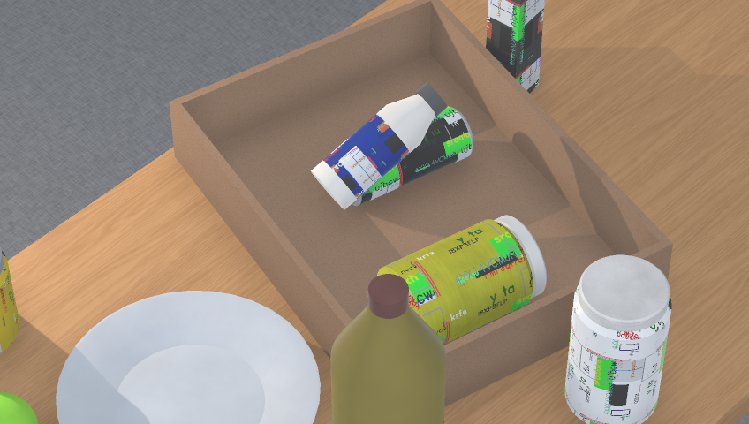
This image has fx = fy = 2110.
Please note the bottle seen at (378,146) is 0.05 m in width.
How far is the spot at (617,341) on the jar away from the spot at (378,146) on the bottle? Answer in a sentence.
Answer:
I get 0.35 m.
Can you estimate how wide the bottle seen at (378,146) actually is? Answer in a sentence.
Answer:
It's 0.05 m.
